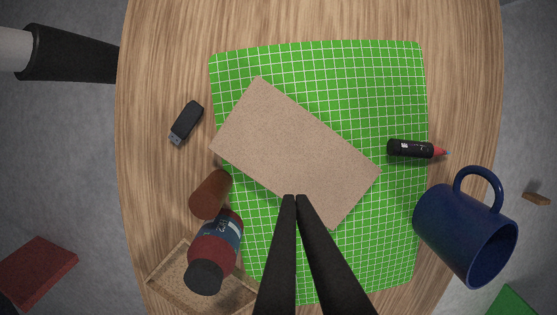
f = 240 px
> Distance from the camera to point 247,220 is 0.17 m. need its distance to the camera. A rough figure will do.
The camera is 0.17 m from point 247,220.
